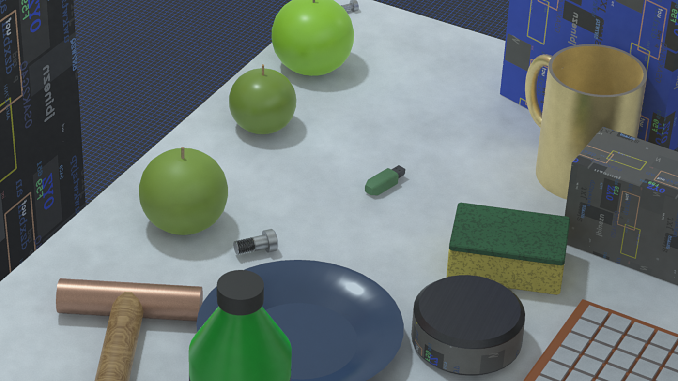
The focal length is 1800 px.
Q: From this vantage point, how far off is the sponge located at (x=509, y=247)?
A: Approx. 1.42 m
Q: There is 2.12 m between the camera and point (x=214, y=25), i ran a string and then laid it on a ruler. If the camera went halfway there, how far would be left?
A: 1.06 m
